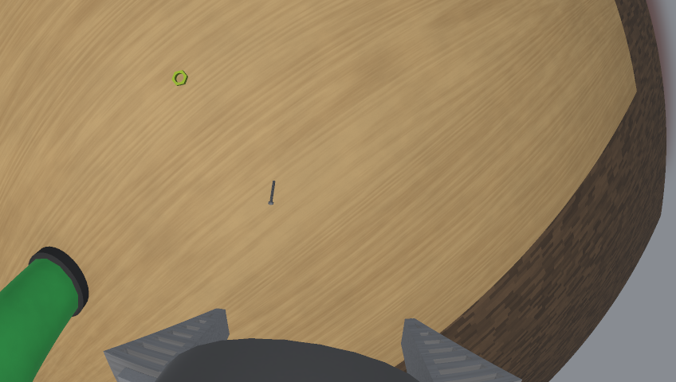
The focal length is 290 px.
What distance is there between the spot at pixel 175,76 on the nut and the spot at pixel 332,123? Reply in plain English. Estimated: 6.1 inches.
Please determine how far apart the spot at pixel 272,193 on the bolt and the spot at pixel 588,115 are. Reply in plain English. It comes to 22.4 inches.
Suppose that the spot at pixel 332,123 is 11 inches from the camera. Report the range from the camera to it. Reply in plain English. The camera is 11 inches from the spot at pixel 332,123.
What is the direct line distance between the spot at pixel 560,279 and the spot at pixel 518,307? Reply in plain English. Straight line: 21 inches.
